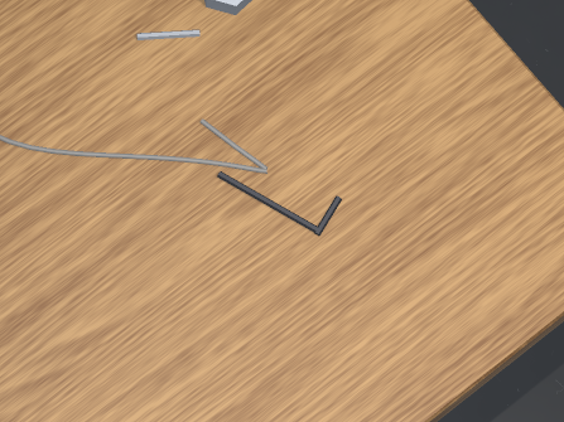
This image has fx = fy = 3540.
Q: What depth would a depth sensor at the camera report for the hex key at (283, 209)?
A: 8.3 ft.
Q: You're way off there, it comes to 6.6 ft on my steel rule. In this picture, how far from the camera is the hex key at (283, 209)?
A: 6.6 ft.
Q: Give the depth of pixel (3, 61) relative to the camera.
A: 6.7 ft.
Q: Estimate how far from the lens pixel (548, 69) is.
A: 8.7 ft.
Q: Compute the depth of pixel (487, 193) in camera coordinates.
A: 6.6 ft.
